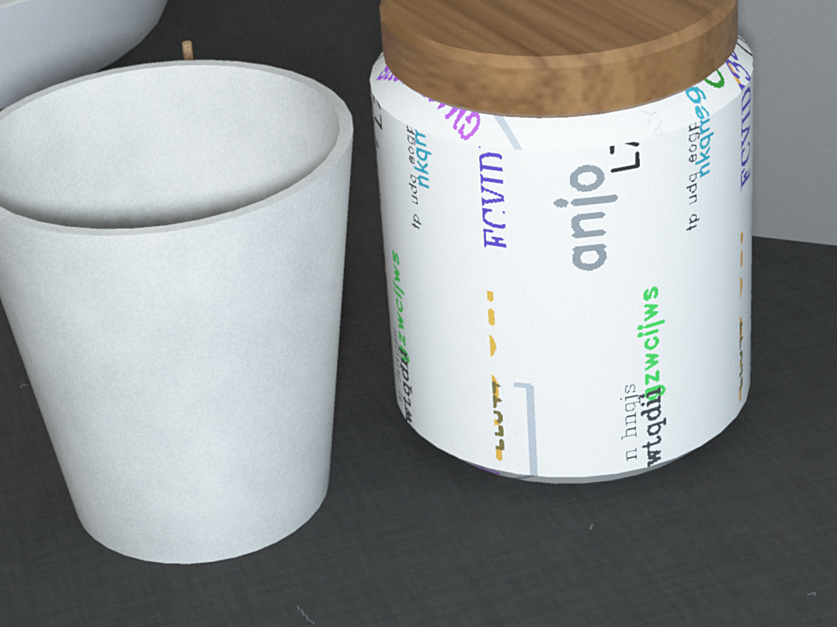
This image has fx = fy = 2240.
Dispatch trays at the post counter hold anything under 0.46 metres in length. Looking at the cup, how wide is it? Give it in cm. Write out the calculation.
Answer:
Distance ≈ 50.9 cm
Endpoints: (24, 364), (344, 250)
Span in pixels = √((344 − 24)² + (364 − 250)²) = 340 px
Physical span = distance × span in pixels ÷ focal length = 50.9 × 340 ÷ 2240 = 7.7 cm
